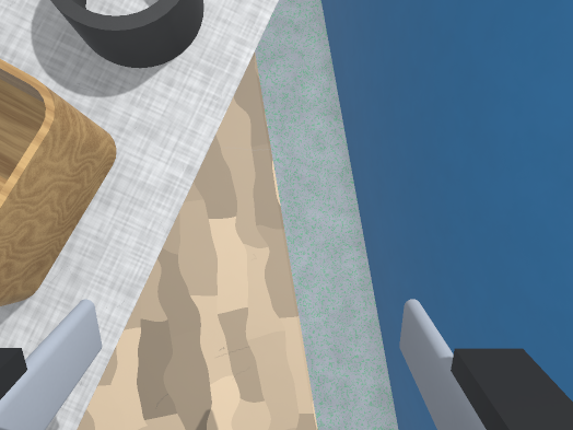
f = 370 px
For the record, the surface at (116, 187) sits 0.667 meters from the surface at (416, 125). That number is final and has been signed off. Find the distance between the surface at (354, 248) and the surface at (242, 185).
Approximately 1.019 meters

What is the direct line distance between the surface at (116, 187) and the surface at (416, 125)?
0.667 meters

